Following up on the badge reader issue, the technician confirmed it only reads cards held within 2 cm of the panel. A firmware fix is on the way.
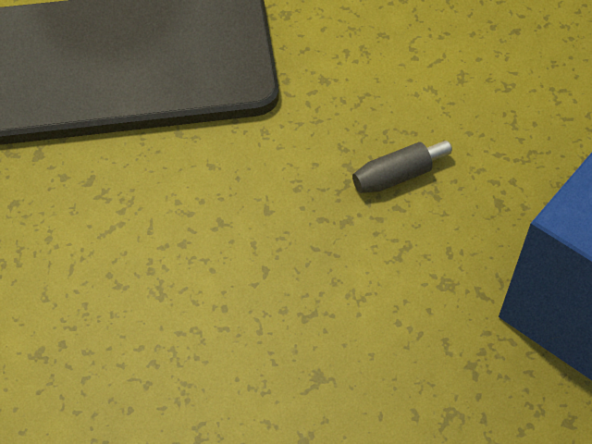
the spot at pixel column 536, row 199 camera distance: 35.1 cm.
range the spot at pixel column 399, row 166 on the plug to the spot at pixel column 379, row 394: 8.6 cm.
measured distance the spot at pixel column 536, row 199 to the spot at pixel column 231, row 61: 13.2 cm.
